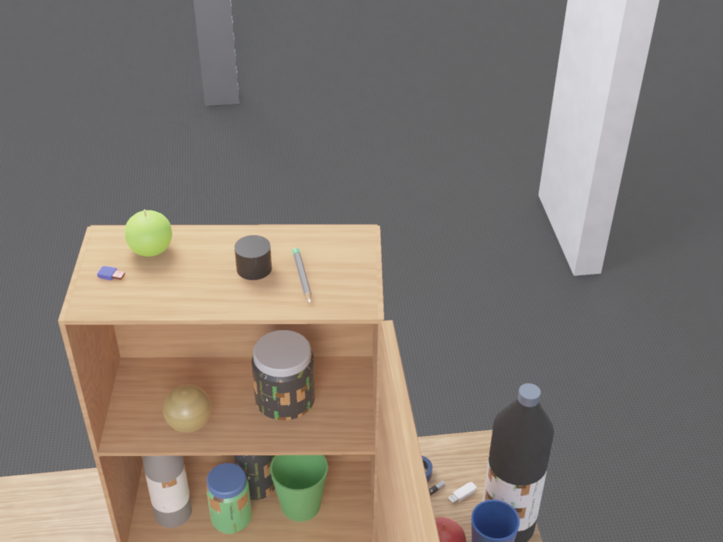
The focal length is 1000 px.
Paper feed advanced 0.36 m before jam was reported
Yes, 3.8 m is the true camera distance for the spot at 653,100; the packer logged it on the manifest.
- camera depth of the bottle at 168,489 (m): 1.53
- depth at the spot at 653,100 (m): 3.8
